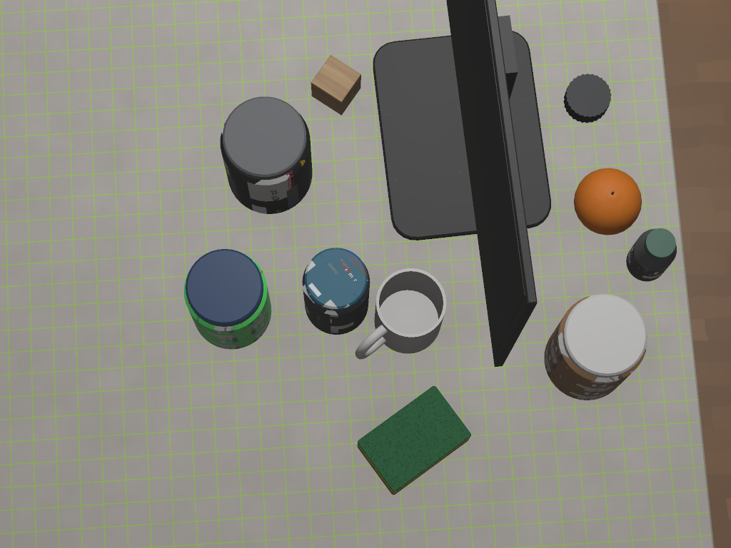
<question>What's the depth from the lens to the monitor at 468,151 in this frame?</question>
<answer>about 5.8 ft</answer>
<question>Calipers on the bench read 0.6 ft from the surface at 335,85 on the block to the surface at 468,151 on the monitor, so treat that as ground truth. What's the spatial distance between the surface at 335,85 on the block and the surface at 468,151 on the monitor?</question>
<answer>0.6 ft</answer>
